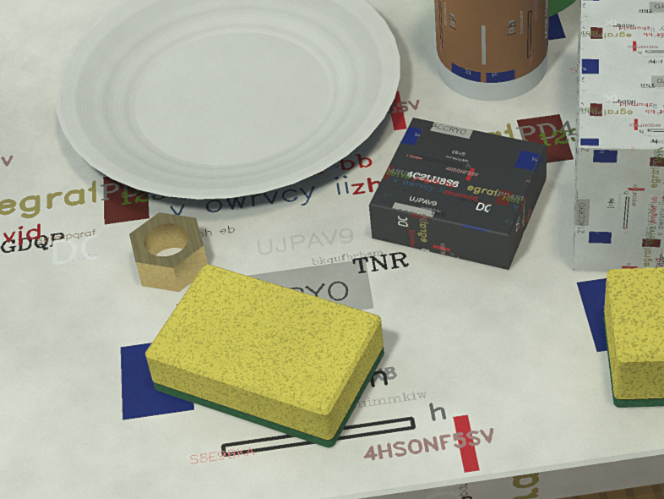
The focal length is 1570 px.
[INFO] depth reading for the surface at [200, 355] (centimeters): 81
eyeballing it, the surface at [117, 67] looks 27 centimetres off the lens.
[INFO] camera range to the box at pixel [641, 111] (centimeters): 81
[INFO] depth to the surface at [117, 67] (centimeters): 100
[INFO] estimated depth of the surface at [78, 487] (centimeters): 80
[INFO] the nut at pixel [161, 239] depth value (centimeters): 89
